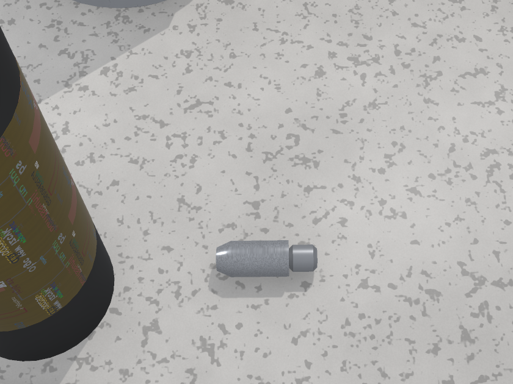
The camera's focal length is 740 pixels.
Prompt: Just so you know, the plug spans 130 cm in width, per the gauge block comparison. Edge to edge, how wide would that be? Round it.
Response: It looks closer to 2 cm, so I'd double-check that 130 cm.

